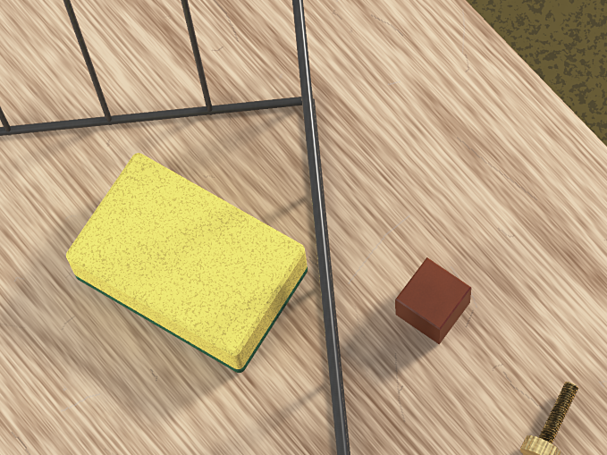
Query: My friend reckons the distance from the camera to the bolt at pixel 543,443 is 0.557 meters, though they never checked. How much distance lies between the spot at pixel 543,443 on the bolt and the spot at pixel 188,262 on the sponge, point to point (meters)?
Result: 0.201
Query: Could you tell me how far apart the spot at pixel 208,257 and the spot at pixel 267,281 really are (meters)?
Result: 0.033
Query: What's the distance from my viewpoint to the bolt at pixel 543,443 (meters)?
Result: 1.035
